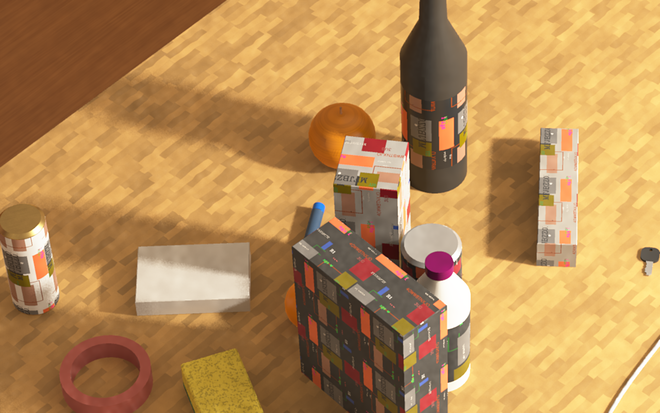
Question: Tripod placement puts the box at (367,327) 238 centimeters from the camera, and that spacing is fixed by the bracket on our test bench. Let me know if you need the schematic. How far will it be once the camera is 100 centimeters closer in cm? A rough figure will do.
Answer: That comes to 138 centimeters.

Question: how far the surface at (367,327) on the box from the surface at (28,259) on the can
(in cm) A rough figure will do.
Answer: 42 centimeters

